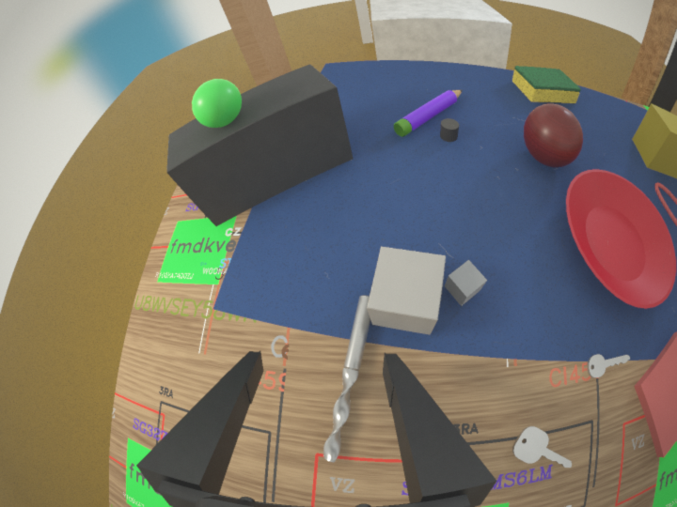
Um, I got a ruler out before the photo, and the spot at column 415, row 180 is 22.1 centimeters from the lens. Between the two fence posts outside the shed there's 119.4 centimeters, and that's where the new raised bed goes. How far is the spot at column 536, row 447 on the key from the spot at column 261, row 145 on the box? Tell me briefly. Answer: I get 26.9 centimeters.
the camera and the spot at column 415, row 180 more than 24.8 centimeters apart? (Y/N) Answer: N.
